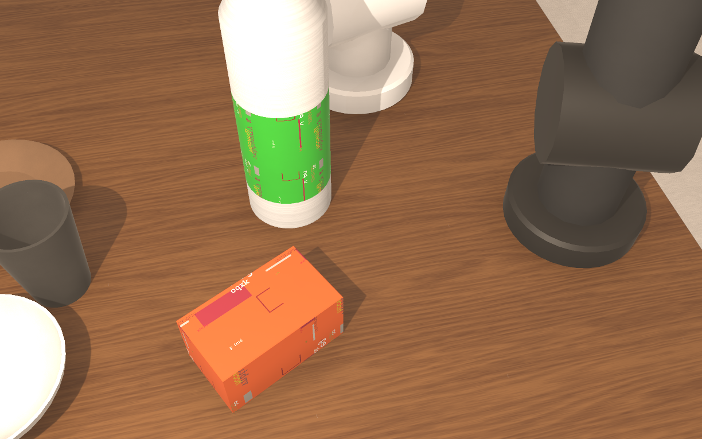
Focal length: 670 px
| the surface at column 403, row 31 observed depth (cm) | 90.9 |
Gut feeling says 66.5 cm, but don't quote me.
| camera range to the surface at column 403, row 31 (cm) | 90.9 |
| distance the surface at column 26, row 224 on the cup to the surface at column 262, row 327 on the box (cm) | 25.1 |
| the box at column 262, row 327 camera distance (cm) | 55.6 |
